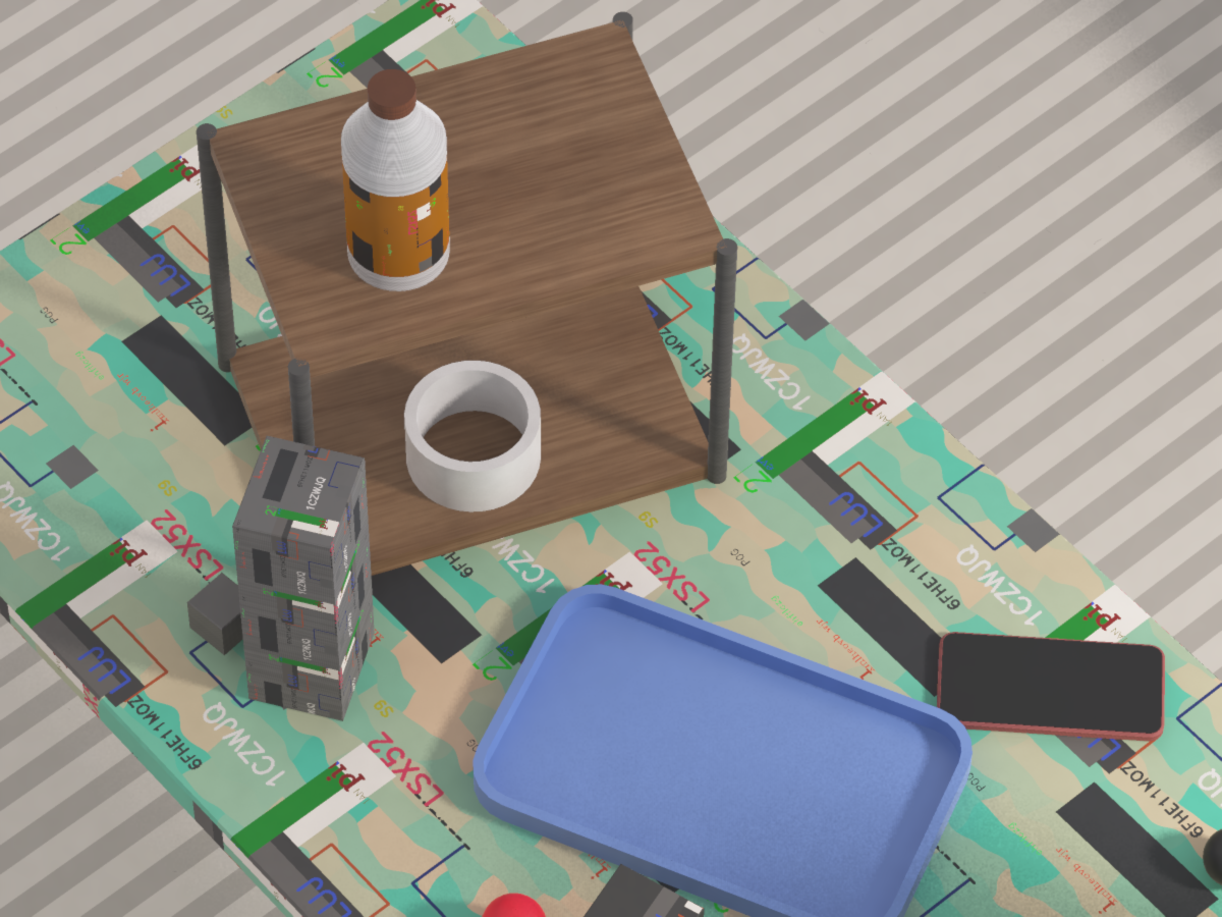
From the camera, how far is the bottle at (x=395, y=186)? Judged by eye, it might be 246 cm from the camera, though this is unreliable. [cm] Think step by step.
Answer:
Physical span: about 6.5 cm
Opposite edges: (343, 182), (447, 178)
Apparent span = sqrt((447 - 343)^2 + (182 - 178)^2) = 104 px
Focal length: about 5050 px
Distance from the camera = focal length * physical span / apparent span = 5050 * 6.5 / 104 = 315.6 cm
